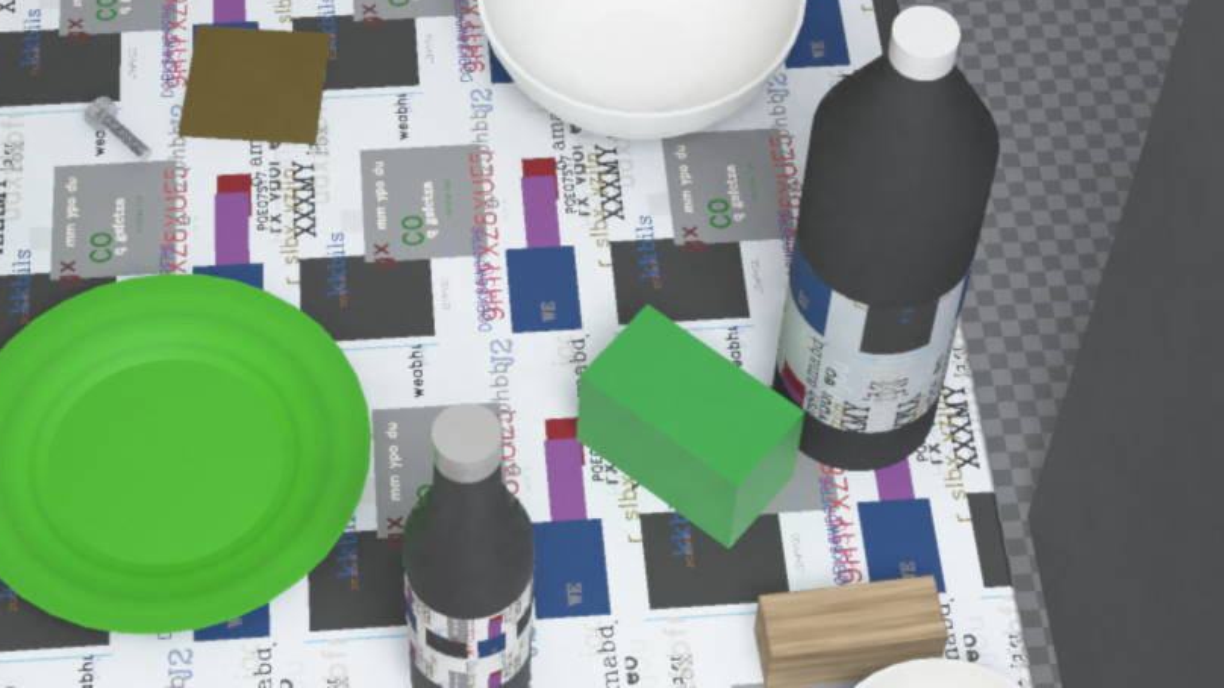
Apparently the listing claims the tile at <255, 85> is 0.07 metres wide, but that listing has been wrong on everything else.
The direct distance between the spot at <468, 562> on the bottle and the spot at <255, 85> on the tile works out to 0.44 metres.
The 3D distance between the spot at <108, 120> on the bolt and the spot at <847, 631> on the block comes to 0.51 metres.
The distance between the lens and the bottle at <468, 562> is 1.24 metres.
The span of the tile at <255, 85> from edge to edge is 0.08 metres.
